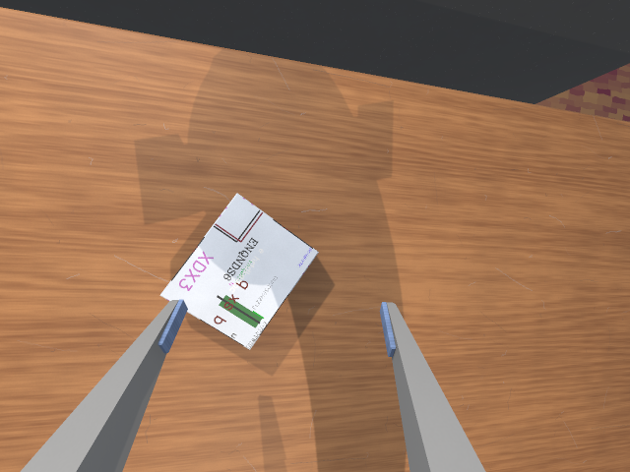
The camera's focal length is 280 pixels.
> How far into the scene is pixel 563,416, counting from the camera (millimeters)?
279 mm
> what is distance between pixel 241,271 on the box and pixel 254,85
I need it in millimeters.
136 mm
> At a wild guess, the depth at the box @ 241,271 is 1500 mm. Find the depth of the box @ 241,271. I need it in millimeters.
188 mm
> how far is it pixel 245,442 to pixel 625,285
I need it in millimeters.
393 mm
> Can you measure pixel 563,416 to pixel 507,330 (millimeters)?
114 mm
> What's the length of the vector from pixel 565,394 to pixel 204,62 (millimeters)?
436 mm
